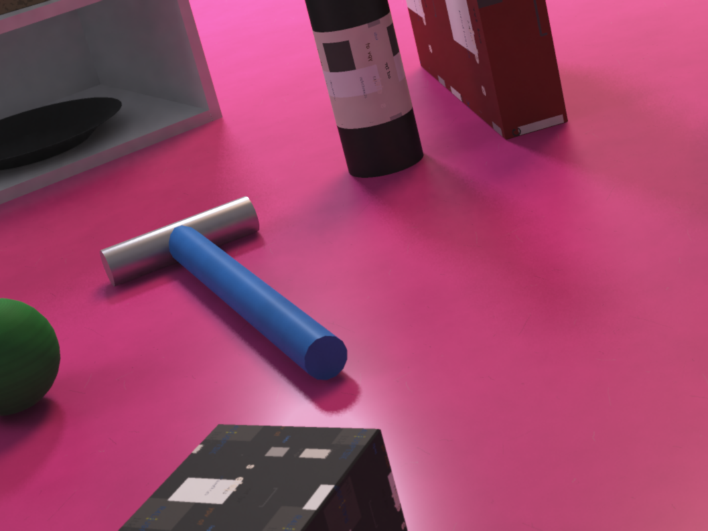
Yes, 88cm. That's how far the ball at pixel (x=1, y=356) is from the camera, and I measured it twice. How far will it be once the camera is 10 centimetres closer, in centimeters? 78 centimetres
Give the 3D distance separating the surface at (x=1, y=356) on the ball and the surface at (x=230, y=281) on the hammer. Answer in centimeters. 18.3 centimetres
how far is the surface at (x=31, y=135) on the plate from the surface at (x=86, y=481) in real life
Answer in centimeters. 91.3 centimetres
